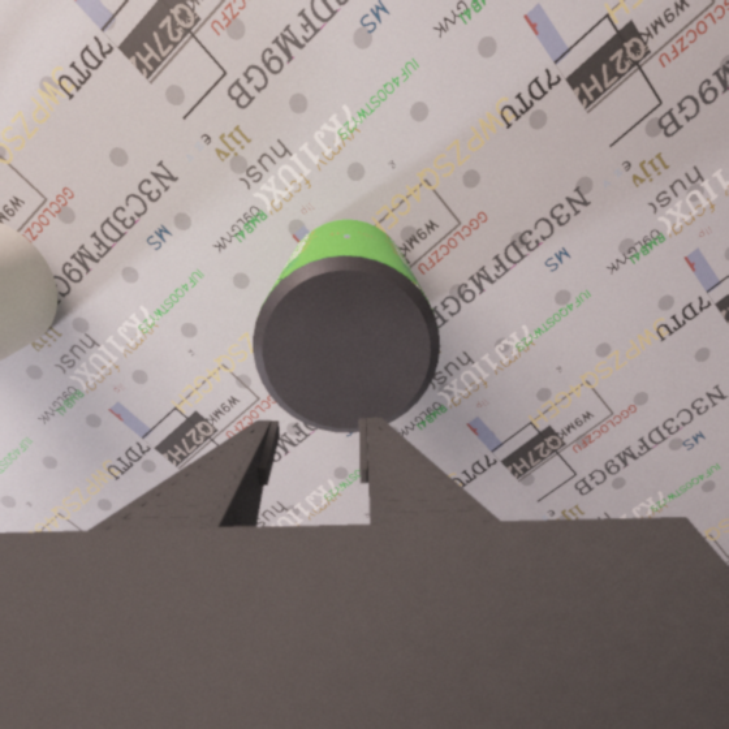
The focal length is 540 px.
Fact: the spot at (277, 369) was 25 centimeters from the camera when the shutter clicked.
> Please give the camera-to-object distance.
25 centimeters
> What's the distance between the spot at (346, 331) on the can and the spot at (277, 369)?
3.7 centimeters
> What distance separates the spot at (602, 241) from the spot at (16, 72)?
41.2 centimeters
